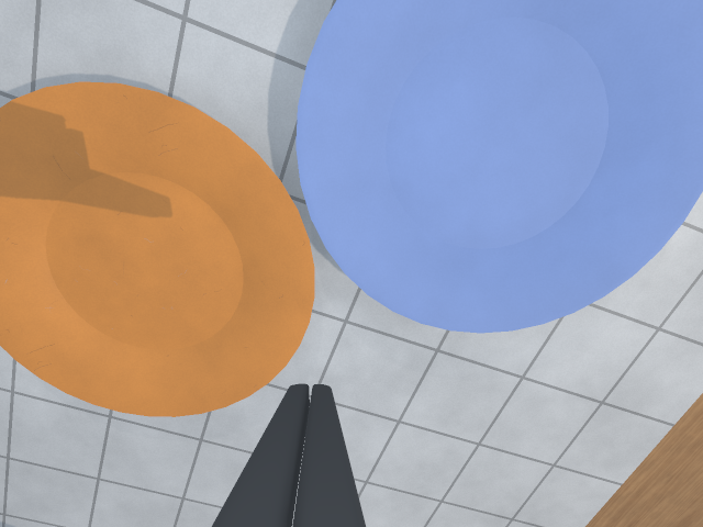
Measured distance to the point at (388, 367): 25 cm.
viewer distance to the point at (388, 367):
25 cm
